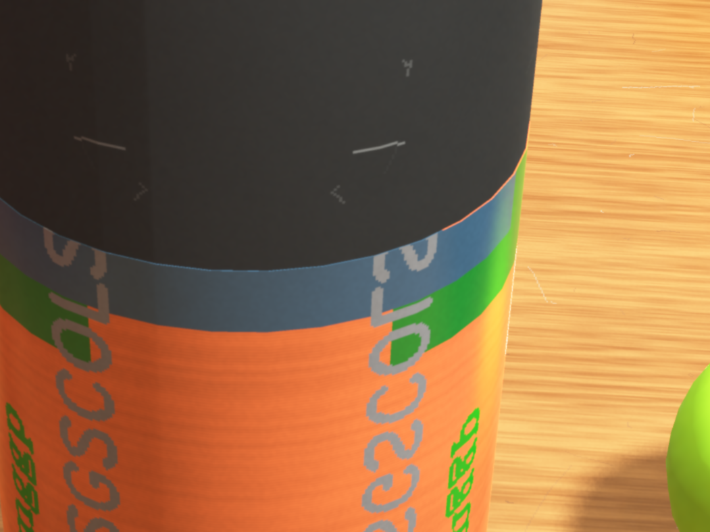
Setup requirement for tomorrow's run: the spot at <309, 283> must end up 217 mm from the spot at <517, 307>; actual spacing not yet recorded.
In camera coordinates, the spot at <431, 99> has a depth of 207 mm.
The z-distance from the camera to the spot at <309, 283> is 214 mm.
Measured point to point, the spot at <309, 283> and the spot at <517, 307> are 248 mm apart.
